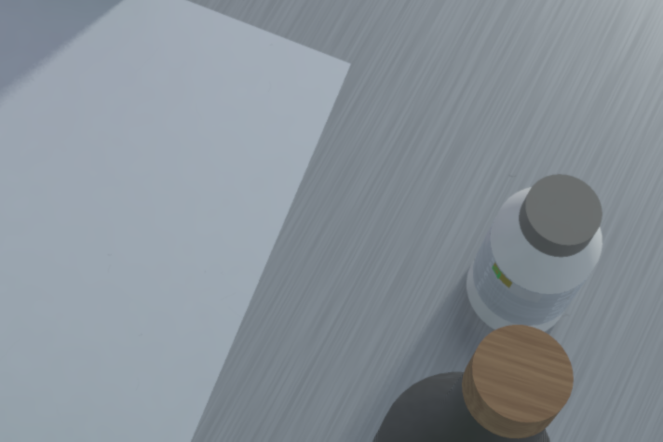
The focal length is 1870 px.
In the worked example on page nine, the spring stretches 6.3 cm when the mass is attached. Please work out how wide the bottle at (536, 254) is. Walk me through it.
Distance ≈ 75.1 cm
Endpoints: (491, 225), (583, 283)
Apparent size = sqrt((583 - 491)^2 + (283 - 225)^2) = 109 px
Actual size = distance * apparent size / focal length = 75.1 * 109 / 1870 = 4.4 cm
